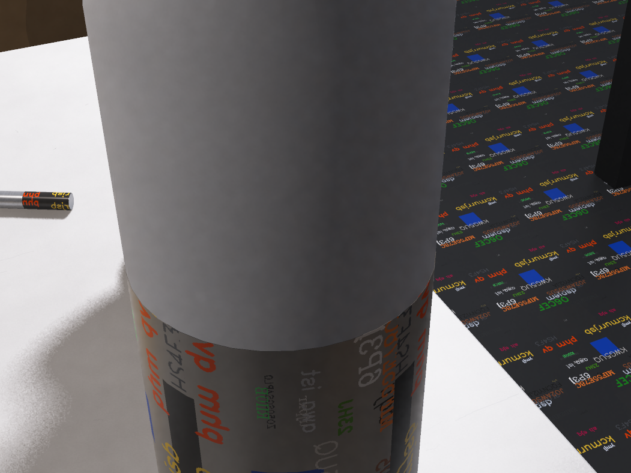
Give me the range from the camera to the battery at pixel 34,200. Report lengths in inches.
It's roughly 21.8 inches from the lens.
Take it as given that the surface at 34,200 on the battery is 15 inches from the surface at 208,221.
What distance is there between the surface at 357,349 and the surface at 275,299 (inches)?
Straight line: 1.2 inches.
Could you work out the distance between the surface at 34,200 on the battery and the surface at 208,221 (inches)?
It's 15 inches, as stated.
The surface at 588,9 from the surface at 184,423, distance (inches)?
I get 123.6 inches.
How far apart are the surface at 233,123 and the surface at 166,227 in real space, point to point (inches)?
It comes to 1.5 inches.
